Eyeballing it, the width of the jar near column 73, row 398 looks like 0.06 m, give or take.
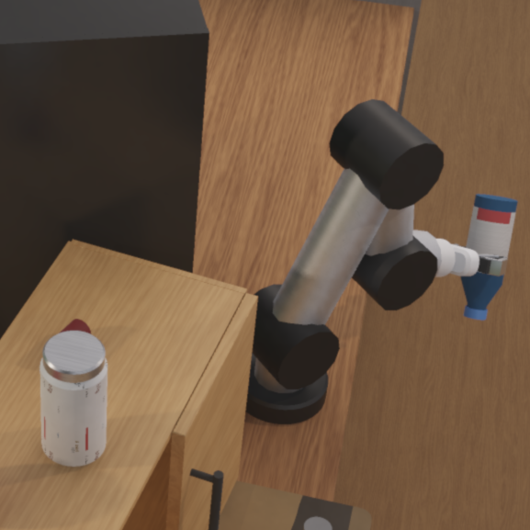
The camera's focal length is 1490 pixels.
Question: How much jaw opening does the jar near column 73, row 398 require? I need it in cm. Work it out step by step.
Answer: Depth ≈ 141.1 cm
Edges: (40, 398), (106, 398)
Apparent size = 106 - 40 = 66 px
True size = depth × apparent size / focal length = 141.1 × 66 / 1490 = 6.3 cm
